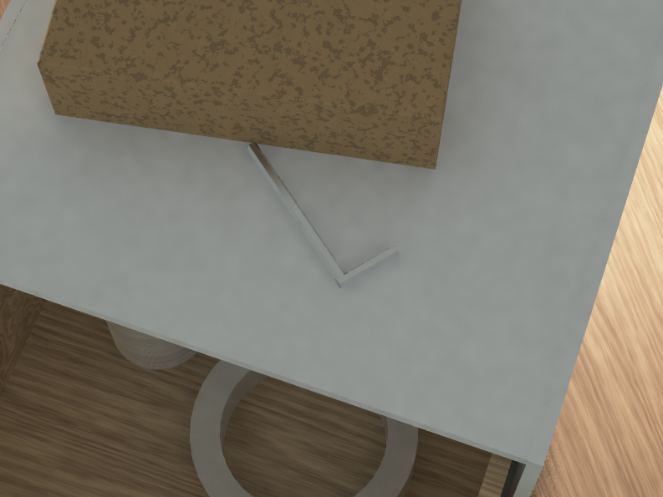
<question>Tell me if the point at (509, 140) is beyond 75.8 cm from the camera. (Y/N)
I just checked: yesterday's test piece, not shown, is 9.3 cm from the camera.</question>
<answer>N</answer>
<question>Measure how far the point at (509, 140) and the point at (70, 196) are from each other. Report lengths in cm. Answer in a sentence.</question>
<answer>It comes to 17.4 cm.</answer>
